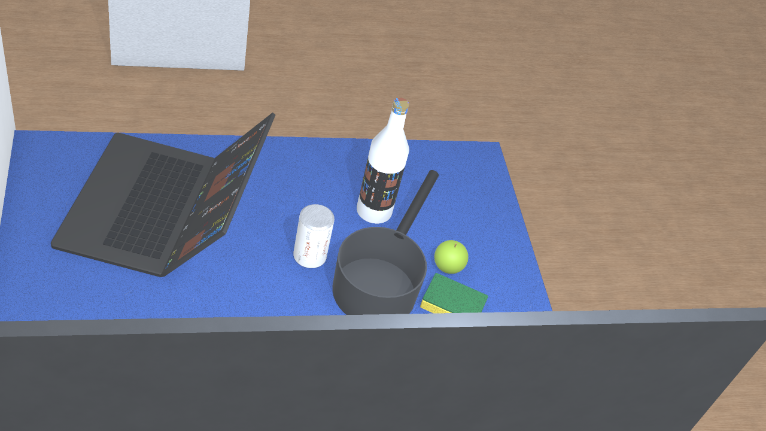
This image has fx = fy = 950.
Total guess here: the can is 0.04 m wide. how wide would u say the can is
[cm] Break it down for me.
Distance: about 179.8 cm
Edge pixels: (297, 233), (330, 239)
Span in pixels = sqrt((330 - 297)^2 + (239 - 233)^2) = 34 px
Physical span = distance * span in pixels / focal length = 179.8 * 34 / 950 = 6.4 cm
